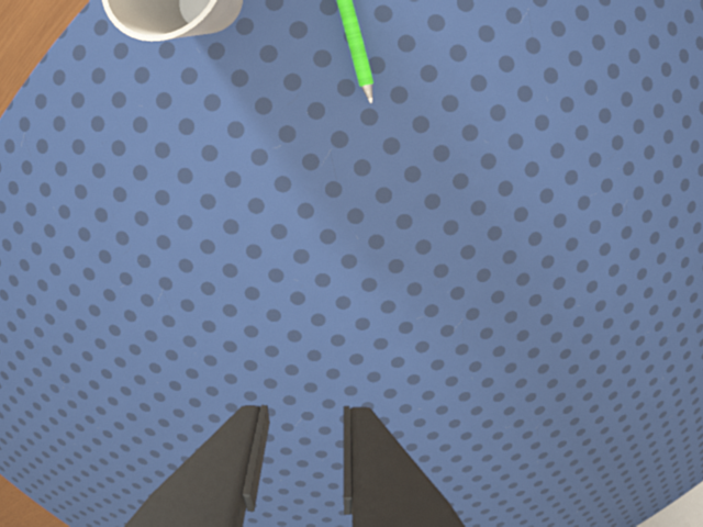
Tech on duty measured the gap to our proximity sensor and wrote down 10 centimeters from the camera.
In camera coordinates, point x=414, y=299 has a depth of 40 centimeters.
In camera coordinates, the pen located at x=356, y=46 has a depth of 30 centimeters.
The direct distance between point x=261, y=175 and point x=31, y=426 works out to 48 centimeters.
